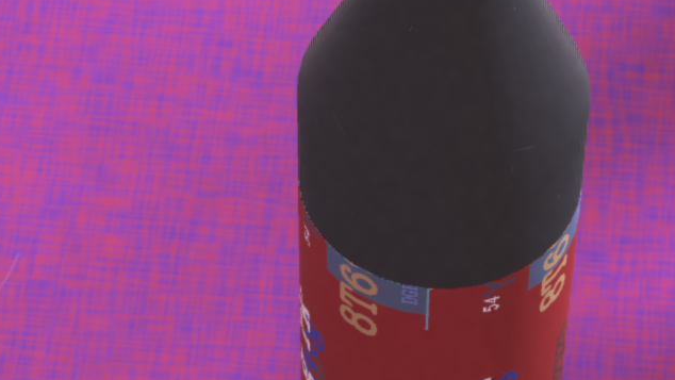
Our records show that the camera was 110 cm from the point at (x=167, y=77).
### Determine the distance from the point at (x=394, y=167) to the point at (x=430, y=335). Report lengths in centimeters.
Straight line: 6.9 cm.

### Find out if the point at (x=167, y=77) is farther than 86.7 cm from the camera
yes

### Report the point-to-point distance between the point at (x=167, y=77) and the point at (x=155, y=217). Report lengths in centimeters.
I get 5.8 cm.

